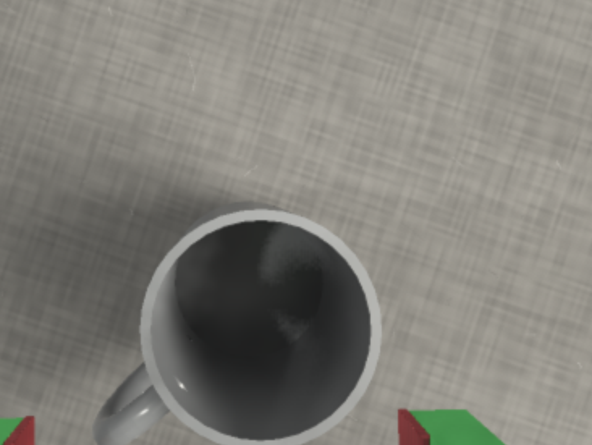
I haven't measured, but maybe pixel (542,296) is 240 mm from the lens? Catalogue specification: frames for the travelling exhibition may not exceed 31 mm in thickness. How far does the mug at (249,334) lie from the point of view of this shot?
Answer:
~320 mm.
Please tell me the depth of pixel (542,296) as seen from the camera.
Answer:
~335 mm.
